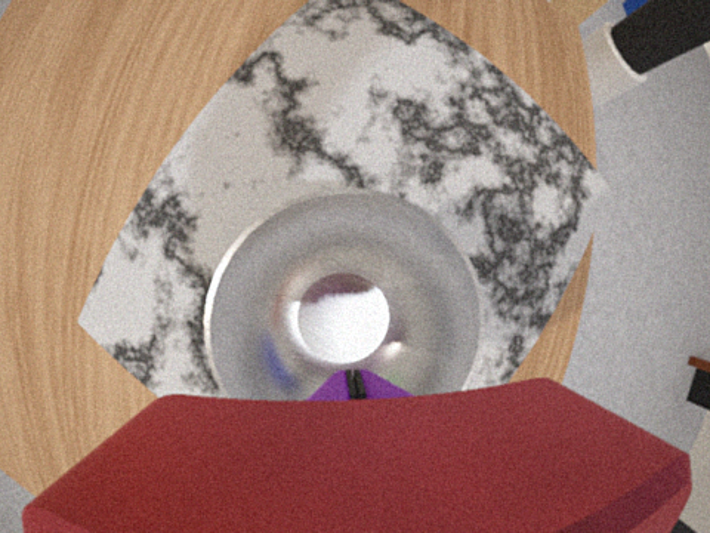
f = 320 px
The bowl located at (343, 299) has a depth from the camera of 22.1 centimeters.
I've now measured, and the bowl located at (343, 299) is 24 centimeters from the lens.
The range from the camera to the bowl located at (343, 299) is 24 centimeters.
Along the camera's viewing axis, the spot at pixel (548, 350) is 27.1 centimeters out.
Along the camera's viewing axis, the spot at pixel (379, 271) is 24 centimeters out.
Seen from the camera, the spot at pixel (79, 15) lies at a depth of 19.1 centimeters.
